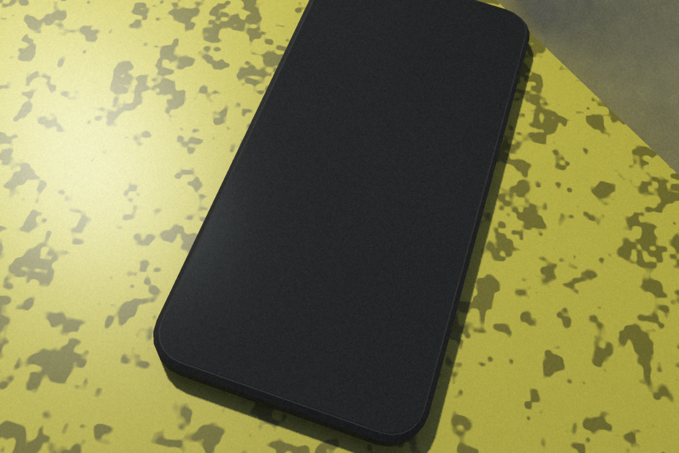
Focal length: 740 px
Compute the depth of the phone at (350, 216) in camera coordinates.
Maybe 0.213 m.
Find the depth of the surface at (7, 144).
Approximately 0.224 m.
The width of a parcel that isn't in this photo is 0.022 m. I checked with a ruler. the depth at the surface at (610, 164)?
0.239 m.
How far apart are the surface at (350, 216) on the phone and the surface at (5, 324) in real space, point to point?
Looks like 0.098 m.
